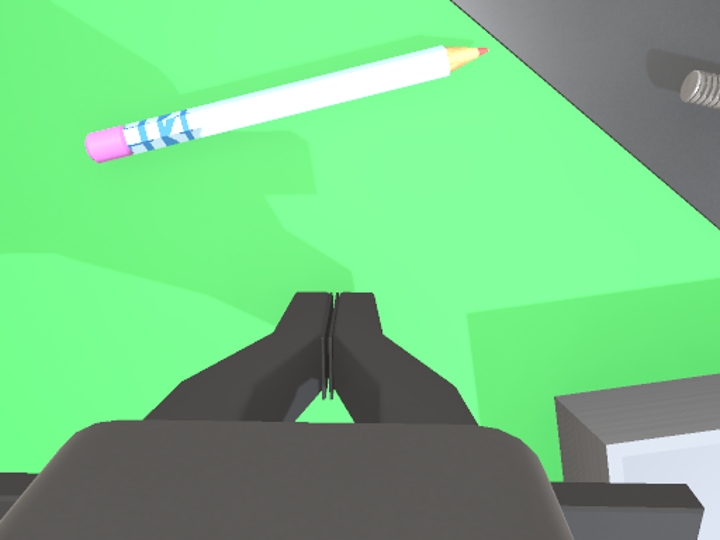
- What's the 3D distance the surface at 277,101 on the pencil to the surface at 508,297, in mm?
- 80mm
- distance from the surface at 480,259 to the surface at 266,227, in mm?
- 58mm
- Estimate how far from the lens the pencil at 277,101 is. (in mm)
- 148mm
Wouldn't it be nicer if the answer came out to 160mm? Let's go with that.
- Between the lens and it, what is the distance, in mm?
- 148mm
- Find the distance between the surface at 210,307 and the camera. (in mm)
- 160mm
